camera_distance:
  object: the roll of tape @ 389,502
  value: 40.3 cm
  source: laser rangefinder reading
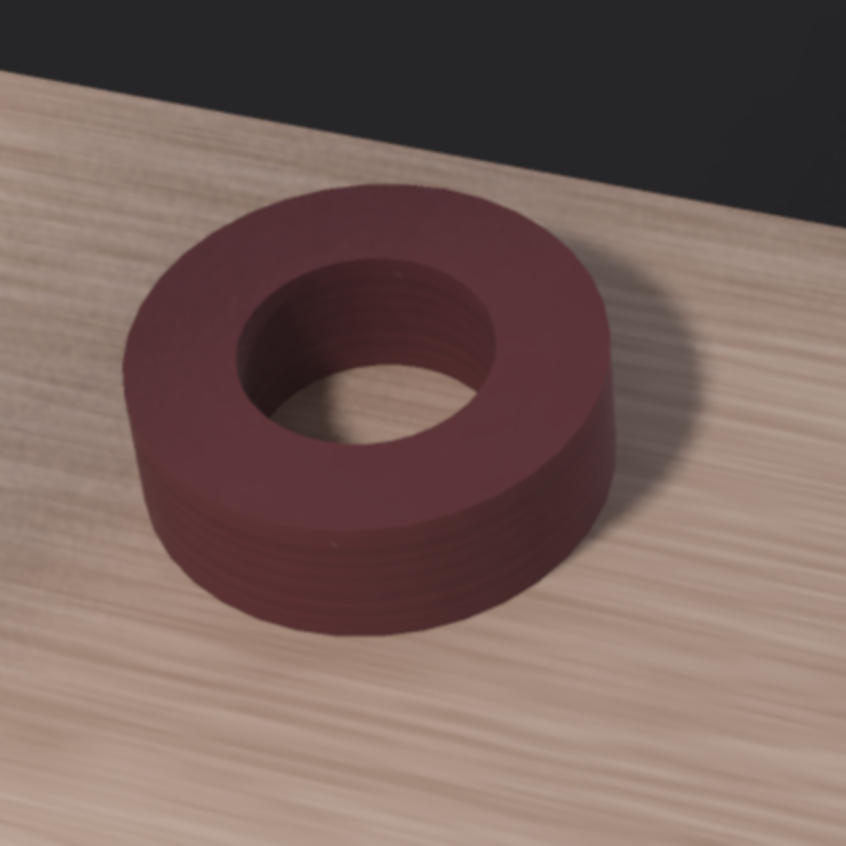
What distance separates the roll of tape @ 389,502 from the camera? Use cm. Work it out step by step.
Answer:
Distance = 40.3 cm (given)
There's nothing to calculate: the depth is 40.3 cm.
